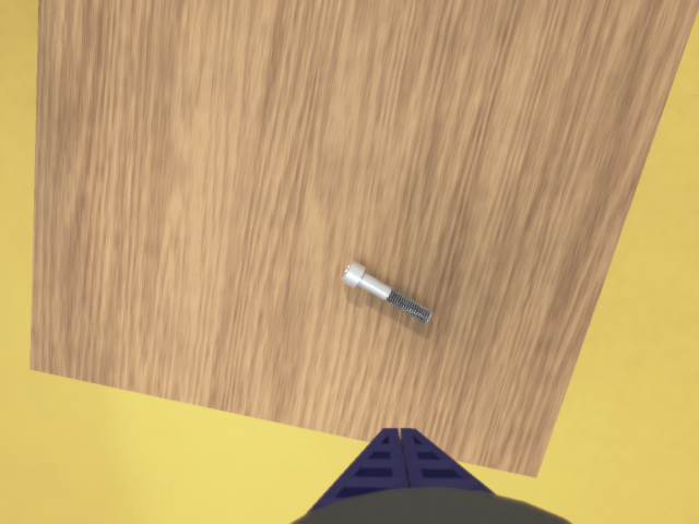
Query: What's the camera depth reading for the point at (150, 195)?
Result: 227 millimetres
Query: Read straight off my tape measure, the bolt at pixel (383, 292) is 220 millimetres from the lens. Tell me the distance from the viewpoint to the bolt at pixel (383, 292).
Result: 220 millimetres
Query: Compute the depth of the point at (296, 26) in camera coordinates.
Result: 205 millimetres
